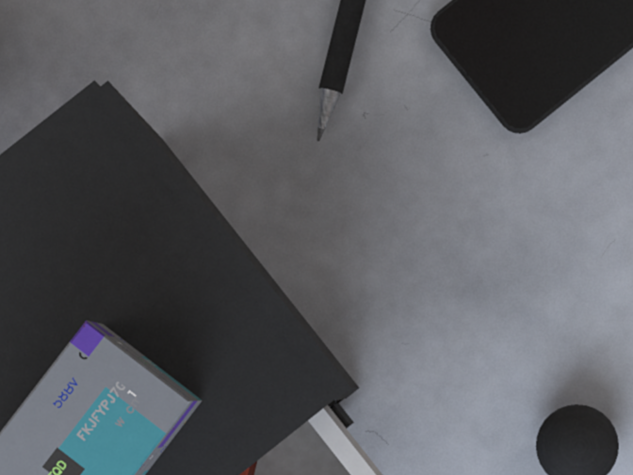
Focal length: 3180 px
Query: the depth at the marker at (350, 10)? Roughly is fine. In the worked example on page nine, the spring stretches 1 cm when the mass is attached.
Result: 155 cm
